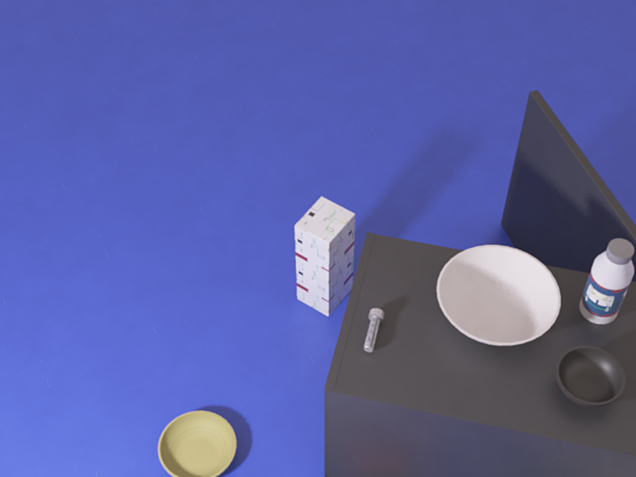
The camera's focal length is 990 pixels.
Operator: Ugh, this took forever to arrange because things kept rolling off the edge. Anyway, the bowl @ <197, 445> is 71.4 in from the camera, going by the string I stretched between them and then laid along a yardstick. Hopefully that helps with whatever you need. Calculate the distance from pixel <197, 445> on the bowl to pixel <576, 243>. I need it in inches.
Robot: I get 31.1 in.
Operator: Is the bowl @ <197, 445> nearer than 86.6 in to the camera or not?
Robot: yep
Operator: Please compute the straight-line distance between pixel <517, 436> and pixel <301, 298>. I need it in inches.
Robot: 27.5 in
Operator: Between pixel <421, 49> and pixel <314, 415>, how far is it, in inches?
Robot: Straight line: 42.4 in.
